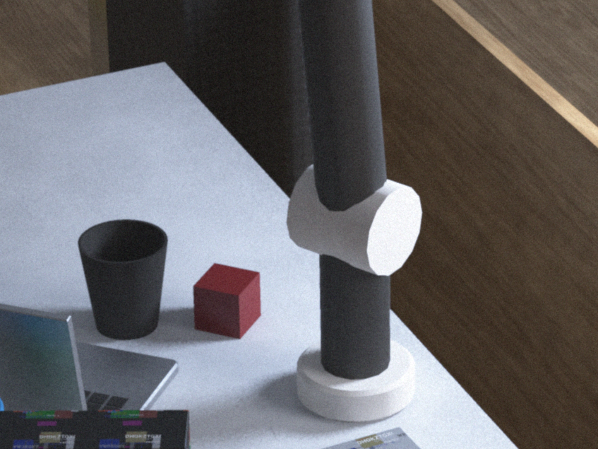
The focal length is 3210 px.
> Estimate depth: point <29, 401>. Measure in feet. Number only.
9.4
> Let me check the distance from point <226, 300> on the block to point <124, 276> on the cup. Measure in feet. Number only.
0.3
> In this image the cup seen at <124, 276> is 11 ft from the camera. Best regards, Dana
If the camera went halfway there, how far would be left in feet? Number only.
5.5
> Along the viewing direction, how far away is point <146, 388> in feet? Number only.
10.8
